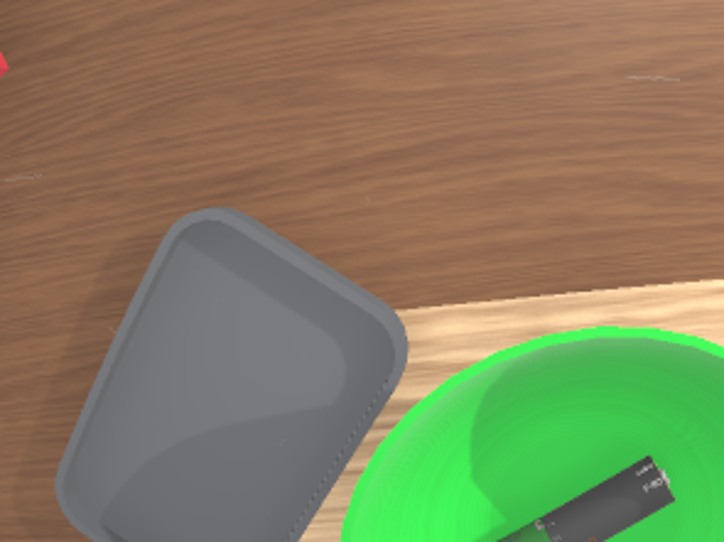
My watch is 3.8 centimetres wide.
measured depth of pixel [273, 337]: 25.5 centimetres.
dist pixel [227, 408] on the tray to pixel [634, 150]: 16.4 centimetres.
